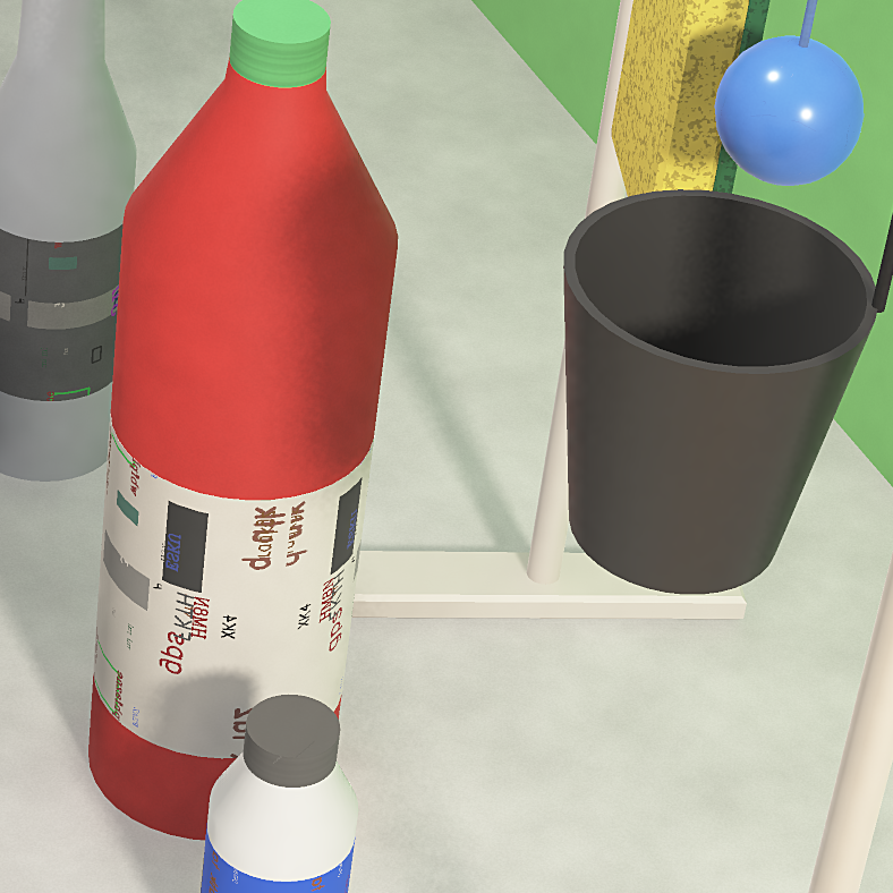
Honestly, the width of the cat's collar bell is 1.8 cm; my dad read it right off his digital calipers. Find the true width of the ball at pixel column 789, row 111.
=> Roughly 4.2 cm
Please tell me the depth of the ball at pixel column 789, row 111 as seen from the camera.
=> Roughly 94 cm
